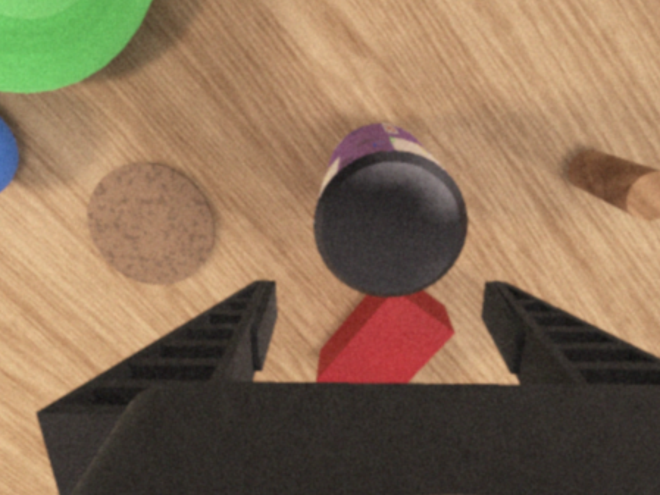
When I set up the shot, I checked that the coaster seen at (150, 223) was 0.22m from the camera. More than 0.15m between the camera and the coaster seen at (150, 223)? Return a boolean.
True
